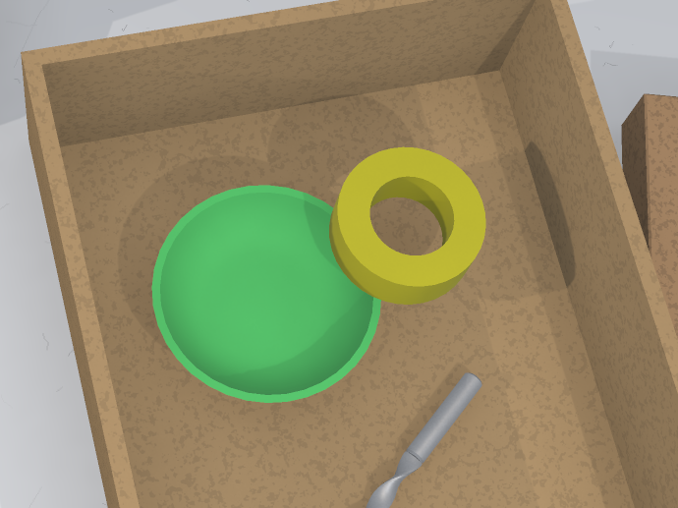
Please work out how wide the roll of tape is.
about 0.055 meters
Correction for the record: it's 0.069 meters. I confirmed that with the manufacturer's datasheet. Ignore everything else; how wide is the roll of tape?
0.069 meters
